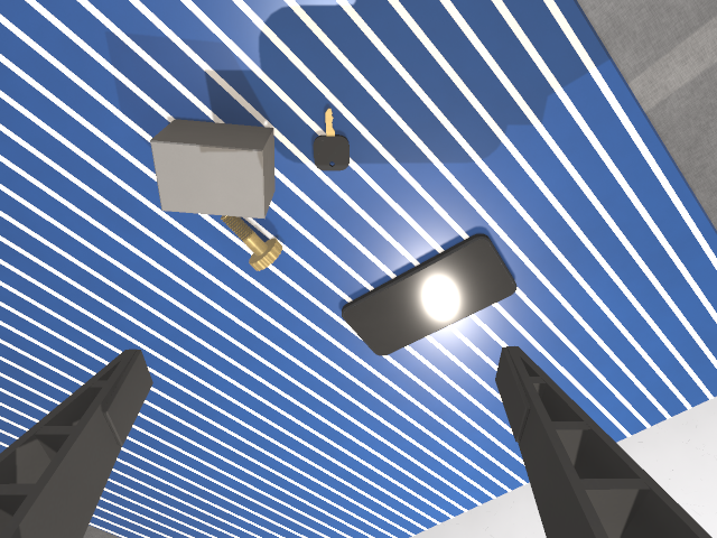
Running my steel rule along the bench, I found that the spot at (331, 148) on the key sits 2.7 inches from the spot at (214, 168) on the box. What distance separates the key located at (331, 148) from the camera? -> about 10.5 inches
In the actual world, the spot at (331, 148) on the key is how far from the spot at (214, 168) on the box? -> 2.7 inches
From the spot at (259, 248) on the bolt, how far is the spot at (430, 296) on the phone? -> about 4.8 inches
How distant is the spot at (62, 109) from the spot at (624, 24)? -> about 29.3 inches
